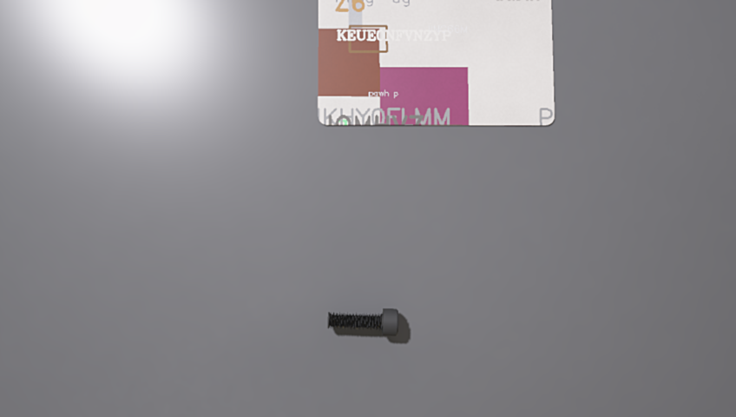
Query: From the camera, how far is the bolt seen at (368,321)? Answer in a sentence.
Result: That's 18.4 cm.
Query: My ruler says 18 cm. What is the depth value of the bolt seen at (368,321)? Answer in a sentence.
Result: It's 18 cm.
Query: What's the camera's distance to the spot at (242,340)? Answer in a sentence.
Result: The depth is 18.5 cm.
